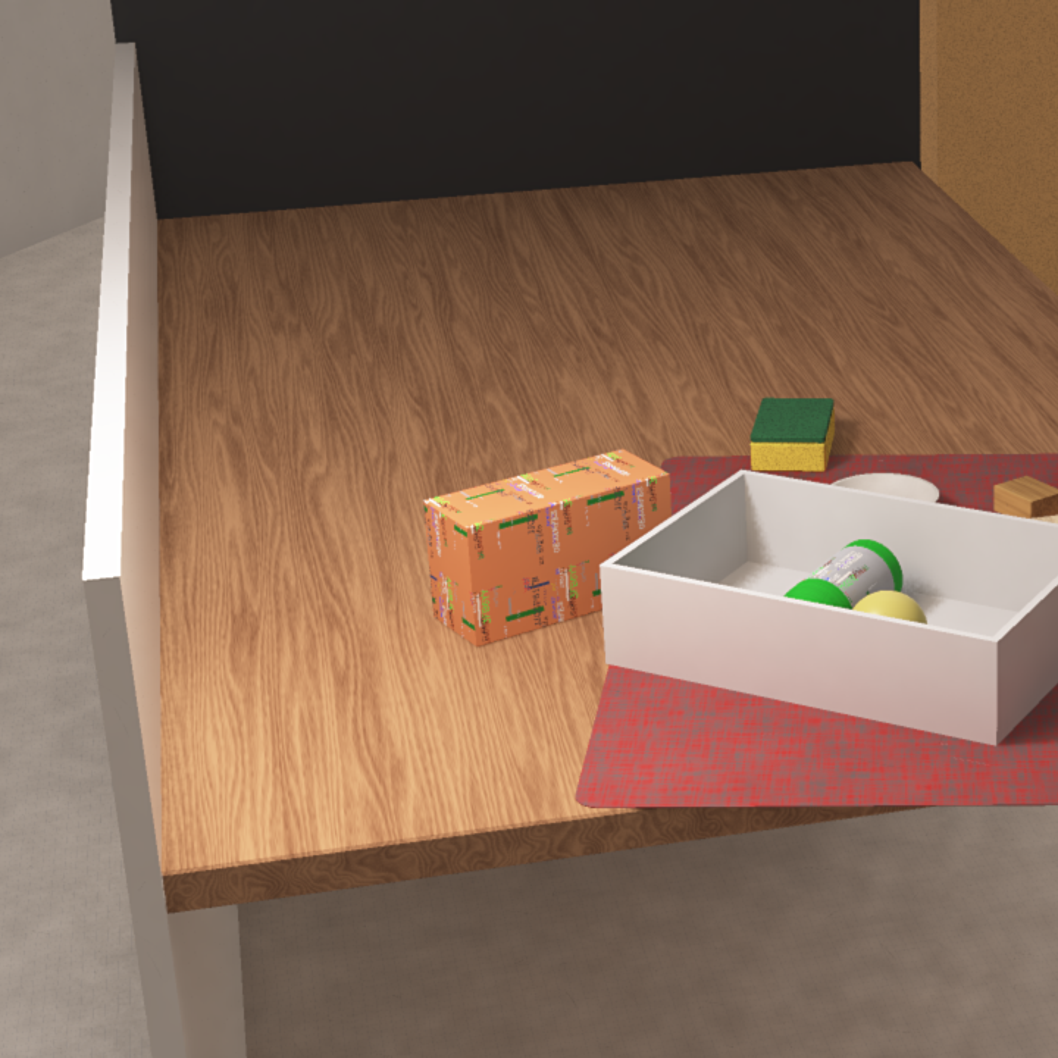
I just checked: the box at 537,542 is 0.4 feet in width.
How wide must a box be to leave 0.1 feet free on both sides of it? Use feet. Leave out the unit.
0.6

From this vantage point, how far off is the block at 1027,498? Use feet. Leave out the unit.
7.6

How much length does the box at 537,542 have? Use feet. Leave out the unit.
0.7

